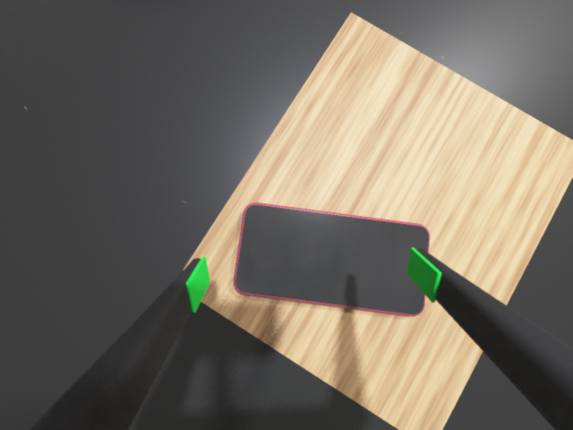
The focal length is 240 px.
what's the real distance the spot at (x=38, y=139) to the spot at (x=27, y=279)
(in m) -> 0.116 m.
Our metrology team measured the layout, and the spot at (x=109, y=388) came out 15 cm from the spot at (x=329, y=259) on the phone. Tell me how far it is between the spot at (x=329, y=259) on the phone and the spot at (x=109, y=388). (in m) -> 0.15 m.
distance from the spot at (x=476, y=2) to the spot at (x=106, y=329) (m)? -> 0.425 m.
